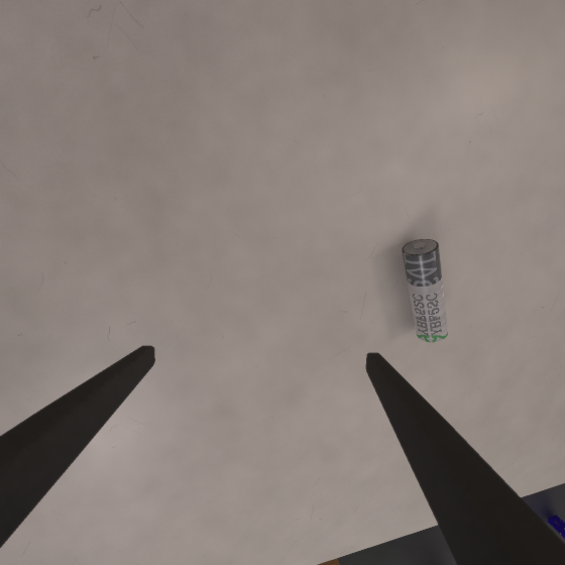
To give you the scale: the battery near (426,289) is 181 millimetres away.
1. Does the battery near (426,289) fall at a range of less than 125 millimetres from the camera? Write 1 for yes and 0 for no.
0
